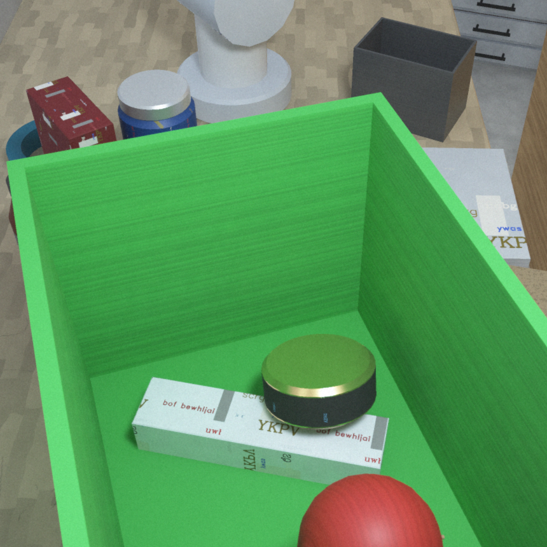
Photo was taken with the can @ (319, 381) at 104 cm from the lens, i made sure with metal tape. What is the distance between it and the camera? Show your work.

Distance from the camera = 104.0 cm, as given
No estimate is needed, so the answer is 104.0 cm.
